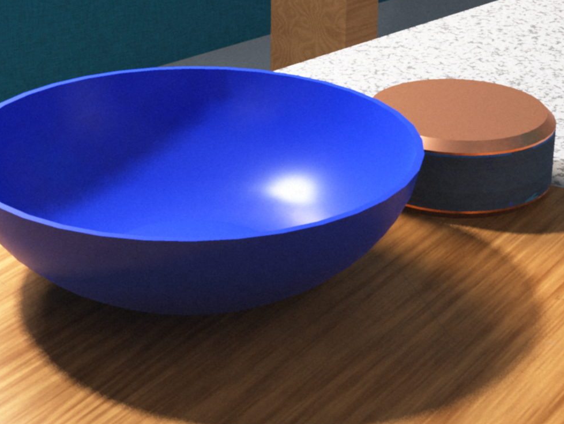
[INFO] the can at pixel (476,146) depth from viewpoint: 0.65m
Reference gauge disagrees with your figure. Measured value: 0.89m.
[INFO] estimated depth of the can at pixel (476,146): 0.89m
